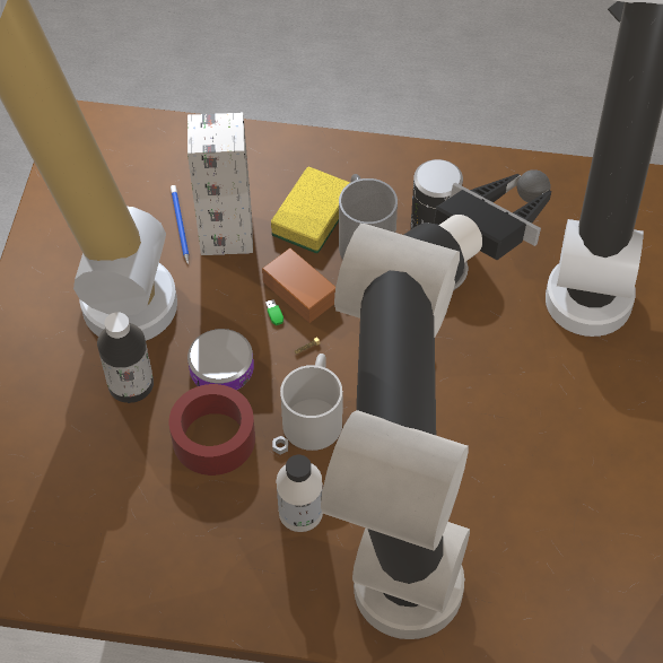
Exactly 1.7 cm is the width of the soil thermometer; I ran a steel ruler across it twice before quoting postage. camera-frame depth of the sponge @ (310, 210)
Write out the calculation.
True span ≈ 7.9 cm
Edge pixels: (286, 199), (337, 220)
Span in pixels = sqrt((337 - 286)^2 + (220 - 199)^2) = 55 px
Focal length ≈ 1430 px
Depth = focal length * true span / span in pixels = 1430 * 7.9 / 55 = 205.4 cm
